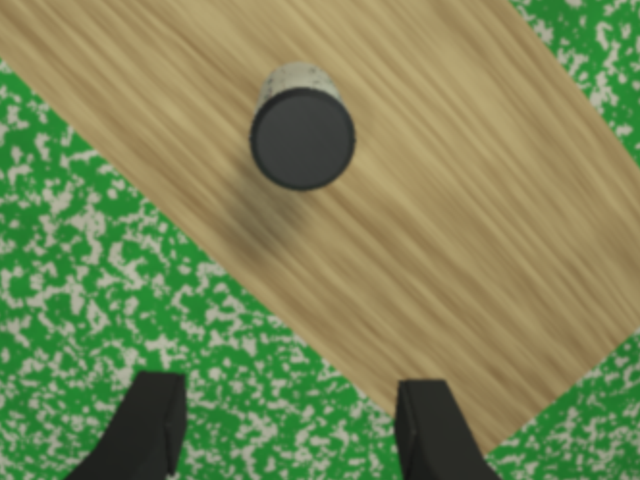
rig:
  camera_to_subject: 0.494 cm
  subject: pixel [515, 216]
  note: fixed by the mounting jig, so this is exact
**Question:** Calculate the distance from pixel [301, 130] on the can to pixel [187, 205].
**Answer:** 0.174 m.

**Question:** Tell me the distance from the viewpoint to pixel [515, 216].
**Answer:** Roughly 0.494 m. The 0.494 cm figure must have the wrong number or unit.

